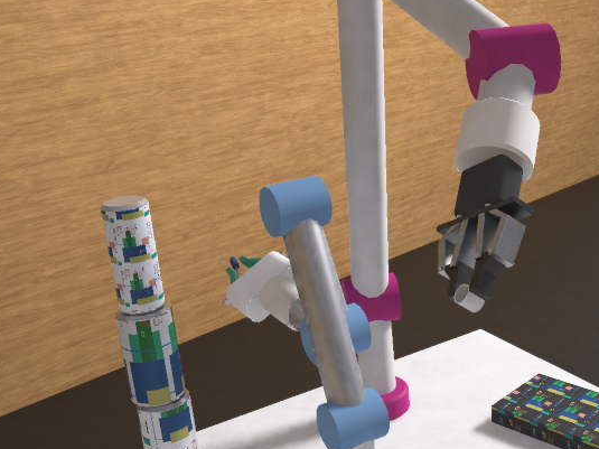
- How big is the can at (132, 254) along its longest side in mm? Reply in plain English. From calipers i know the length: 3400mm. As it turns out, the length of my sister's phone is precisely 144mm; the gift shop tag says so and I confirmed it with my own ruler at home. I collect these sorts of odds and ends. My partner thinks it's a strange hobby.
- I think there's been a mix-up: it looks like 140mm, not 3400mm.
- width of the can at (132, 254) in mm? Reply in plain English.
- Maybe 52mm.
